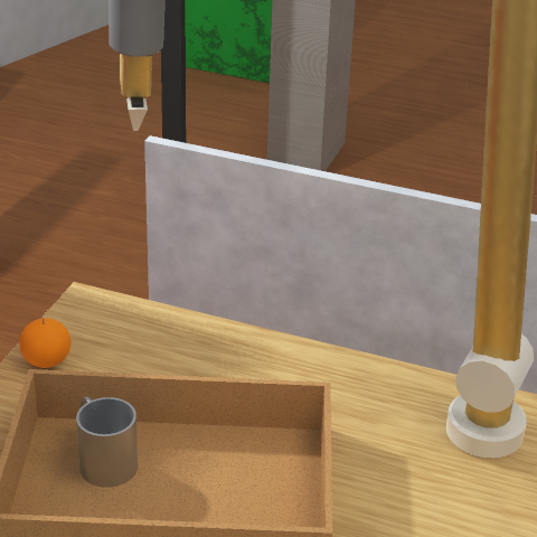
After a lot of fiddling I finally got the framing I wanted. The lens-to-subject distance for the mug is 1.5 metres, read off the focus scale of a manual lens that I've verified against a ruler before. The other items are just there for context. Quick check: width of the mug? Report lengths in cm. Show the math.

Distance from the camera = 150.0 cm (your figure)
Endpoints: (78, 443), (136, 440)
Apparent size = √((136 - 78)² + (443 - 440)²) = 58 px
Focal length ≈ 1230 px
Real size = distance from the camera × apparent size / focal length = 150.0 × 58 / 1230 = 7.1 cm
